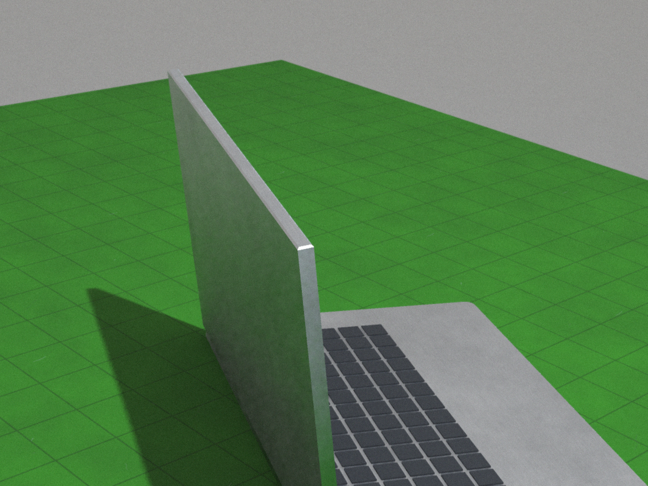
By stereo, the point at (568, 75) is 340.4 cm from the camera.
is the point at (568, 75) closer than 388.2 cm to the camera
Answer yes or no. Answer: yes
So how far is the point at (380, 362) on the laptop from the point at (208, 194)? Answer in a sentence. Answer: The Euclidean distance from the point at (380, 362) on the laptop to the point at (208, 194) measures 14.8 cm.
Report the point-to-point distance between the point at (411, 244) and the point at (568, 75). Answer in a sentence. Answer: The distance from the point at (411, 244) to the point at (568, 75) is 260.7 cm.
